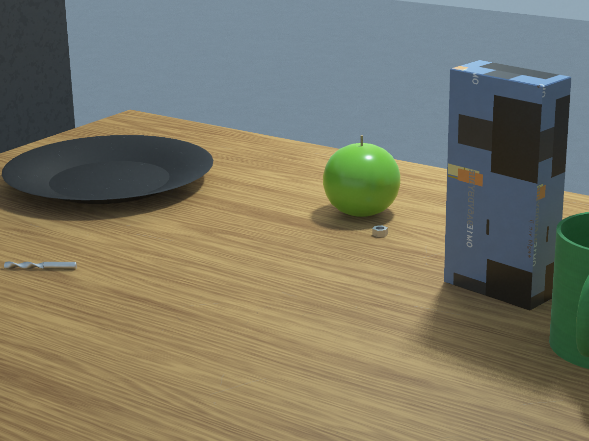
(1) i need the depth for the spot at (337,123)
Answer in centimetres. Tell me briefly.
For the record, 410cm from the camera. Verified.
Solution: According to the information above, 410 cm.
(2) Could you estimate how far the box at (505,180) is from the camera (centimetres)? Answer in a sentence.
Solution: That's 97.8 cm.
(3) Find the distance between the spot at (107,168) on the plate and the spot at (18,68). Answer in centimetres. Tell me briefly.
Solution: 29.8 cm
